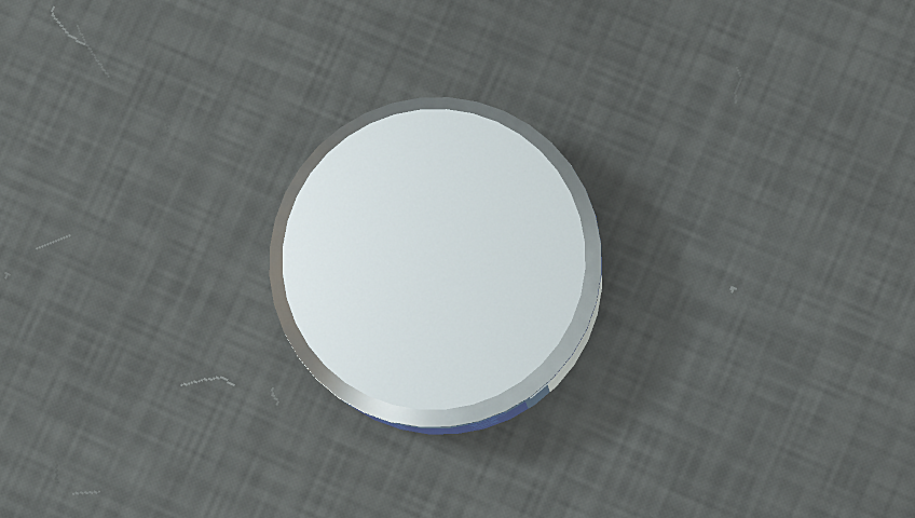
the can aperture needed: 84 mm.
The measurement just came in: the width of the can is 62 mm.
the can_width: 62 mm.
